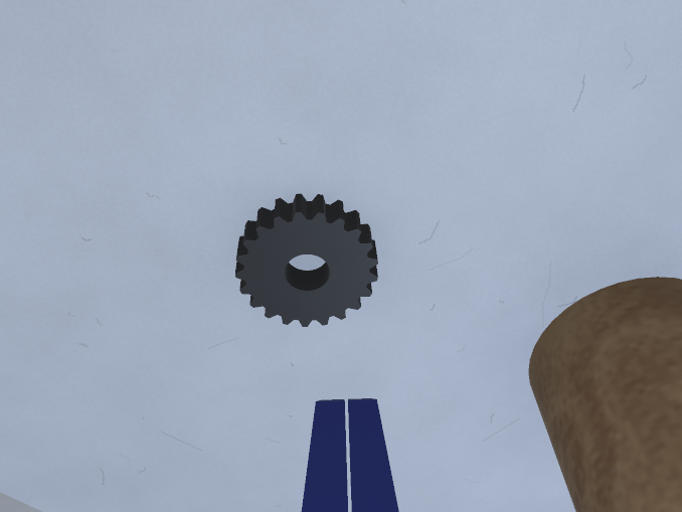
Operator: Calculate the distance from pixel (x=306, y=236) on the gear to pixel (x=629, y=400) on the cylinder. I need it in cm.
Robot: 8.9 centimetres
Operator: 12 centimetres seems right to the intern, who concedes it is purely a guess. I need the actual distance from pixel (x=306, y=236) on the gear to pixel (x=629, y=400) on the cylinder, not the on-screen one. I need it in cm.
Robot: 8.9 centimetres
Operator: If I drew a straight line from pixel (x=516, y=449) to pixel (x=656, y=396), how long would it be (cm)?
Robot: 8.1 centimetres
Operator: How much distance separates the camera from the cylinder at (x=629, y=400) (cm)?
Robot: 17 centimetres
